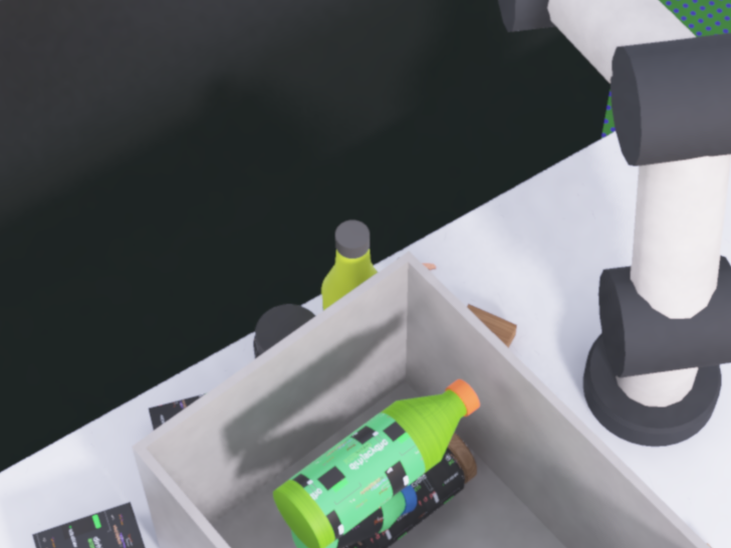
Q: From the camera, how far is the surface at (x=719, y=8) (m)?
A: The scene depth at the surface at (x=719, y=8) is 2.81 m.
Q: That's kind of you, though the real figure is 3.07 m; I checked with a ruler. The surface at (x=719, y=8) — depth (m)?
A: Along the camera's viewing axis, the surface at (x=719, y=8) is 3.07 m out.
